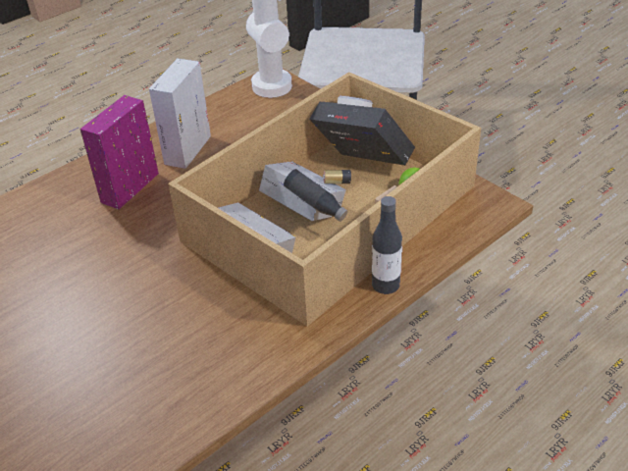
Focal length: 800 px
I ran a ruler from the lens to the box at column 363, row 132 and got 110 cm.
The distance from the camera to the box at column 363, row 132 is 110 cm.
